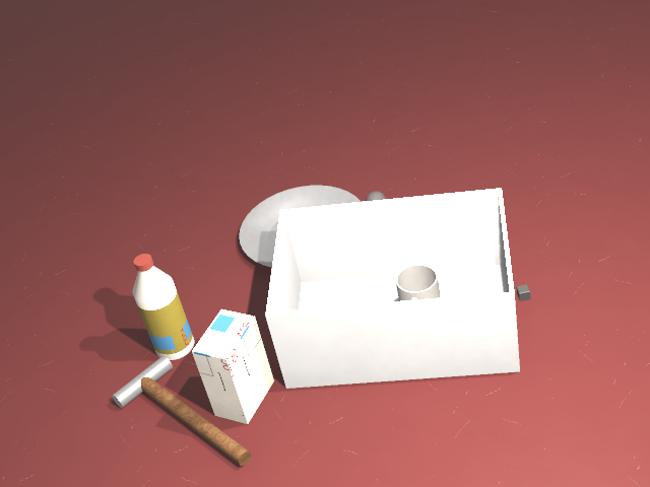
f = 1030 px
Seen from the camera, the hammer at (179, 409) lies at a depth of 1.67 m.
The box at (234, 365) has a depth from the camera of 1.58 m.
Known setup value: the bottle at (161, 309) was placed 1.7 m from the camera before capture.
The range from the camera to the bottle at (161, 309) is 1.7 m.
